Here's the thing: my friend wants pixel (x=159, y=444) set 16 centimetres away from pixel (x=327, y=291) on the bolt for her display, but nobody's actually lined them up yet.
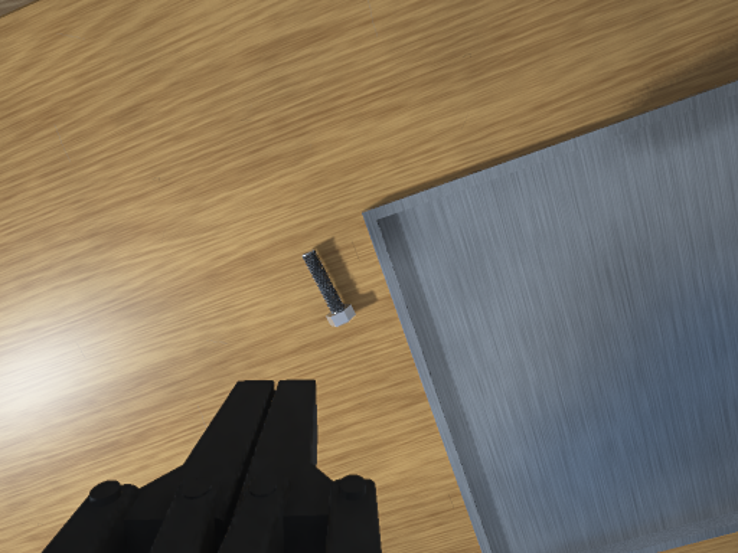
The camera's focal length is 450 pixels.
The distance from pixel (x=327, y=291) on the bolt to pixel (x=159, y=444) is 14 centimetres.
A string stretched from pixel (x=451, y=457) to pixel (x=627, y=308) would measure 12 centimetres.
